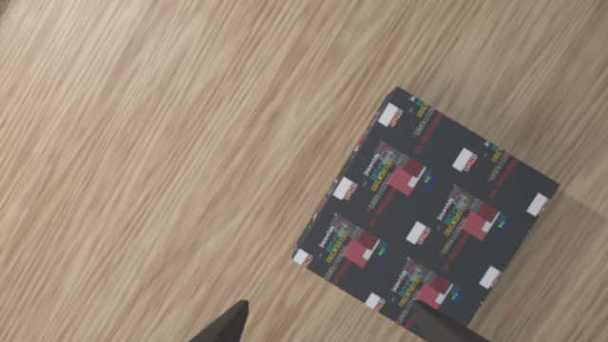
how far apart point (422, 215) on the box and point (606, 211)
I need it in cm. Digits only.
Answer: 15
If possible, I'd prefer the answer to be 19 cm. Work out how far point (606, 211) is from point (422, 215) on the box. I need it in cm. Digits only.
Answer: 15
